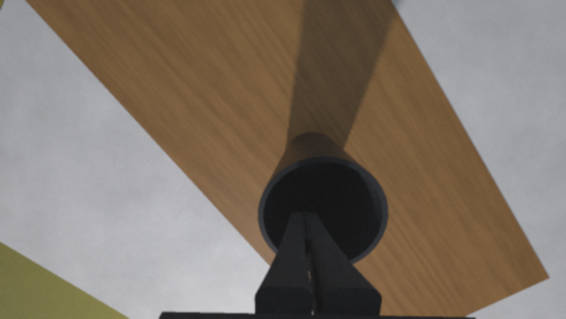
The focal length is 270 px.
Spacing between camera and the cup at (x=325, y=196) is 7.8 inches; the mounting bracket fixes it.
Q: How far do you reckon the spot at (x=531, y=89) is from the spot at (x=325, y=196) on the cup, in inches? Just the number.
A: 6.7
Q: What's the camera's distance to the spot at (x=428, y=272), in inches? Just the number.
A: 9.8
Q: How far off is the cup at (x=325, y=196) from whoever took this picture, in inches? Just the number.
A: 7.8
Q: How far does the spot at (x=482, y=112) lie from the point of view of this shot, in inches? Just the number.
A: 7.9
